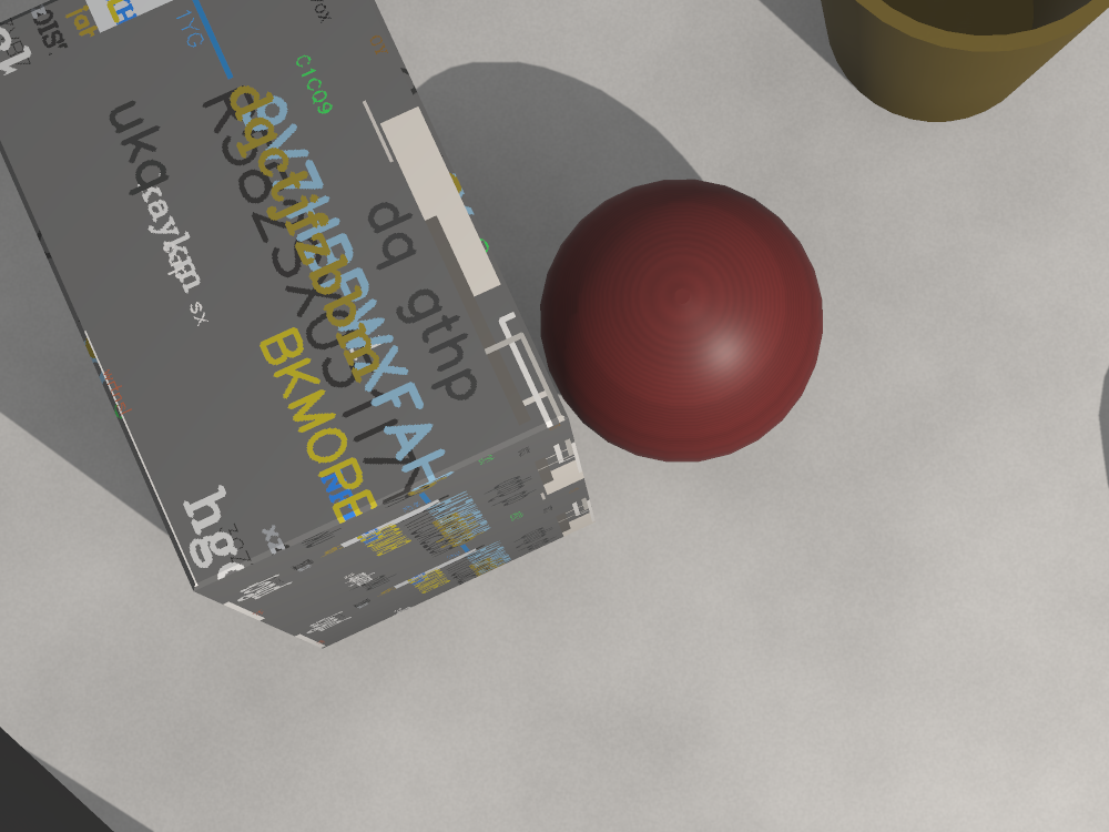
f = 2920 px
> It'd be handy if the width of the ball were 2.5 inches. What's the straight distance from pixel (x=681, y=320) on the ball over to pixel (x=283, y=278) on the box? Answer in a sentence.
Measured in 3D, the distance from pixel (x=681, y=320) on the ball to pixel (x=283, y=278) on the box is 5 inches.
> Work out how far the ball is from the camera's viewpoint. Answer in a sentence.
The depth of the ball is 21.9 inches.
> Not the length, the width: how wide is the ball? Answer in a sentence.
The ball has a width of 2.2 inches.
